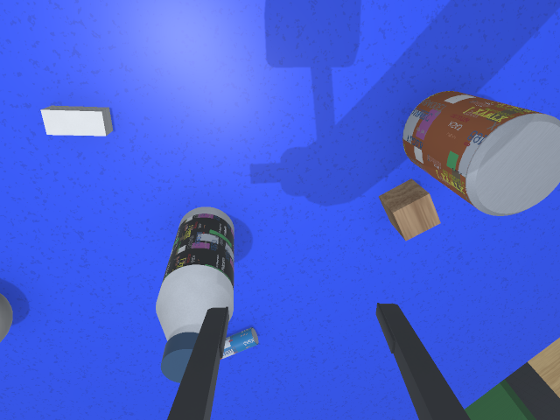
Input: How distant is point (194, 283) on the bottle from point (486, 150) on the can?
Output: 21.2 centimetres
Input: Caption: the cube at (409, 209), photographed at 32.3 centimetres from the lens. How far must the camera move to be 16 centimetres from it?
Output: 16.3 centimetres
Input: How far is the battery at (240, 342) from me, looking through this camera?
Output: 40.1 centimetres
